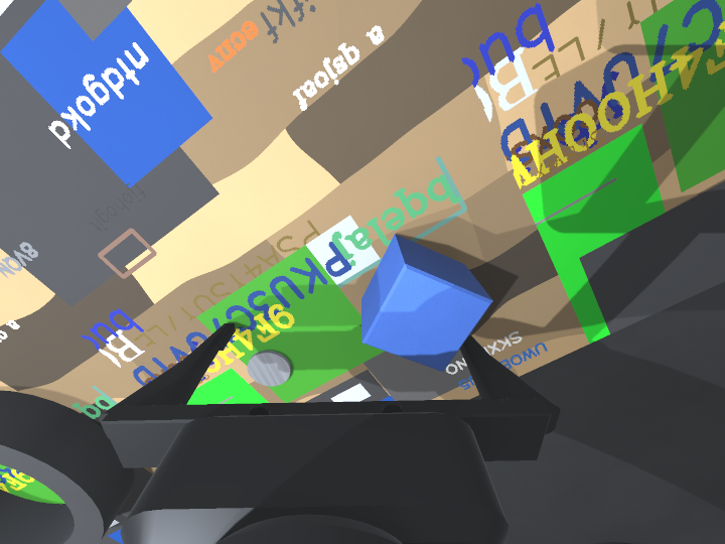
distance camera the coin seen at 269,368 146mm.
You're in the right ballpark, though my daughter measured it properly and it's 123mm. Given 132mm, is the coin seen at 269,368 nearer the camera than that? Yes
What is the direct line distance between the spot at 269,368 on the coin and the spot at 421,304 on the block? 71mm
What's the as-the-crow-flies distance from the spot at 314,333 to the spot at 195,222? 55mm
